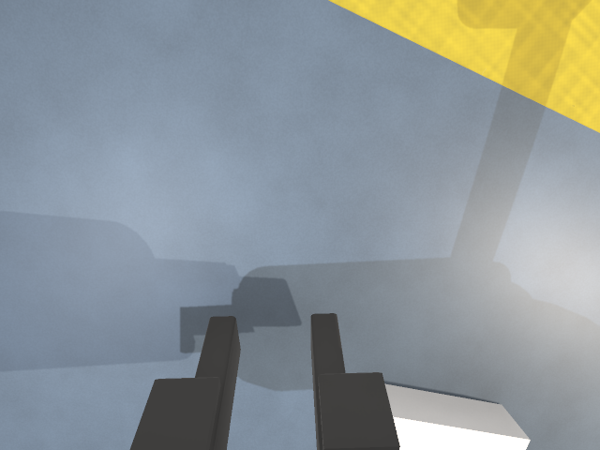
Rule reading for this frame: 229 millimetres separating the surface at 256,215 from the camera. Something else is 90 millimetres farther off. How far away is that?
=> 319 millimetres
